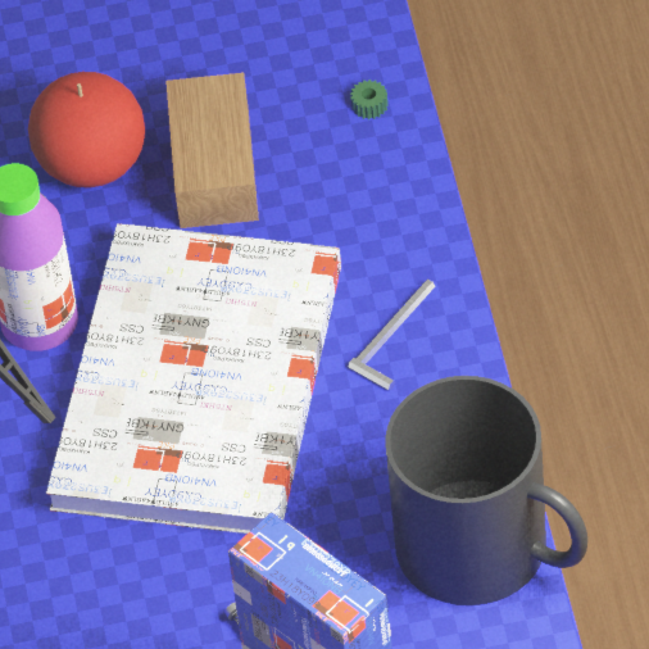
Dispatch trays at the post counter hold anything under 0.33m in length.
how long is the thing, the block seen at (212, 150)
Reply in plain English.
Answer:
The overall length of the block seen at (212, 150) works out to 0.1m.
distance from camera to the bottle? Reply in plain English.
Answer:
The bottle sits 2.92m from the camera.
